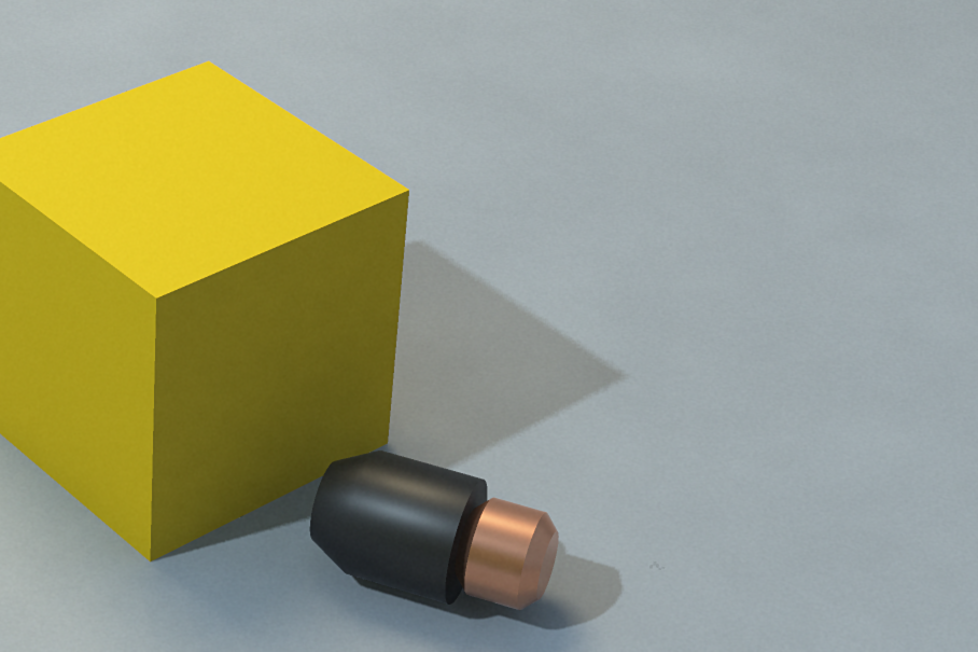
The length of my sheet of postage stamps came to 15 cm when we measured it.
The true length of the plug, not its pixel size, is 4 cm.
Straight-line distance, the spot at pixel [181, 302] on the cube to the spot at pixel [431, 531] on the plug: 5.5 cm.
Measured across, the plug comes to 2.1 cm.
